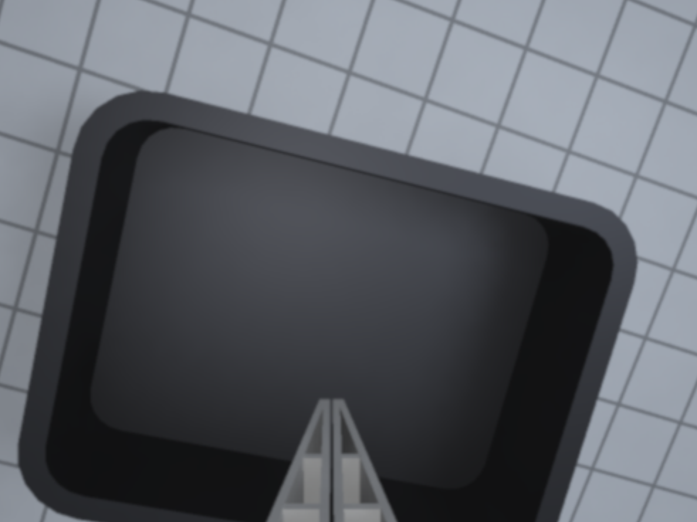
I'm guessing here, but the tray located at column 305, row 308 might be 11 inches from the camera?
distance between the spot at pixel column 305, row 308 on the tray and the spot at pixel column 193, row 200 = 2 inches
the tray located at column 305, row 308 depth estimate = 8 inches
